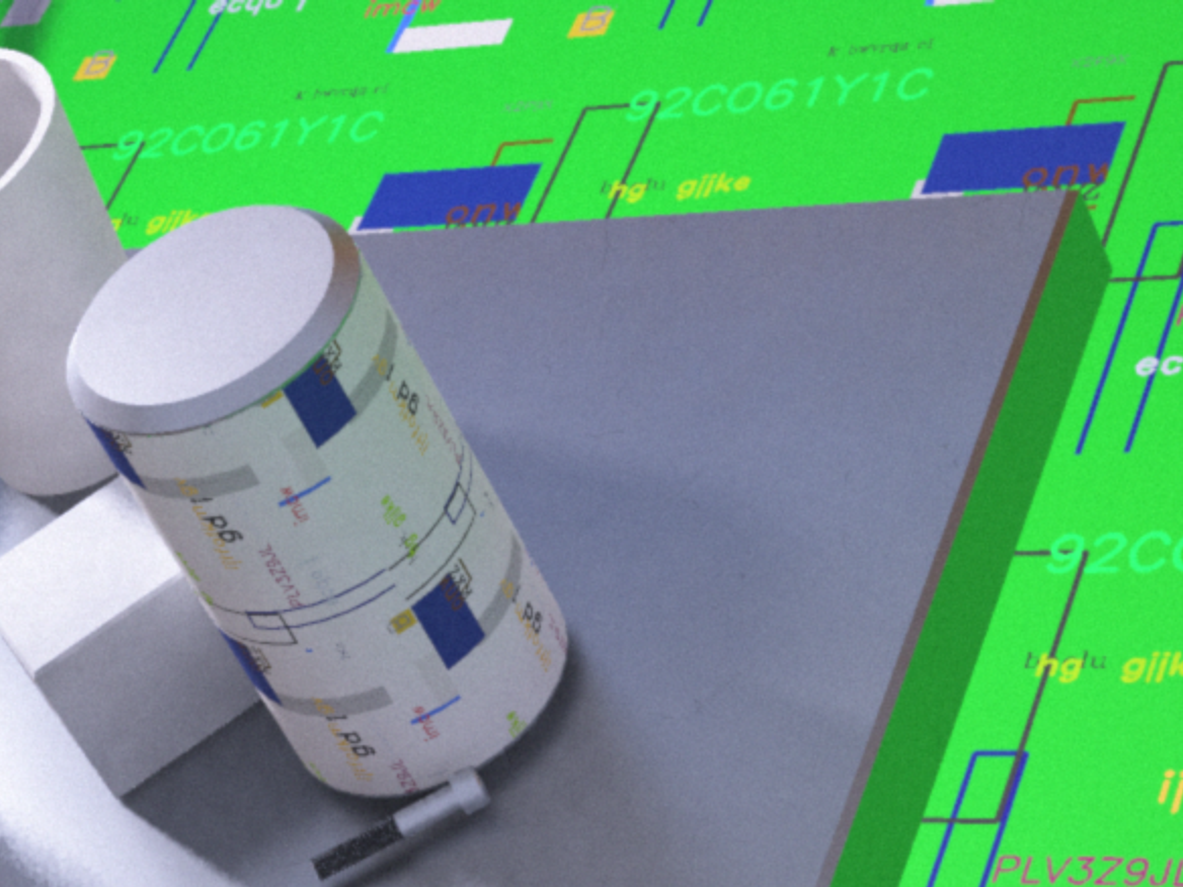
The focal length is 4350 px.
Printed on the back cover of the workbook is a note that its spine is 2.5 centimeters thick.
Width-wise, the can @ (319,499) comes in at 6.5 centimeters.
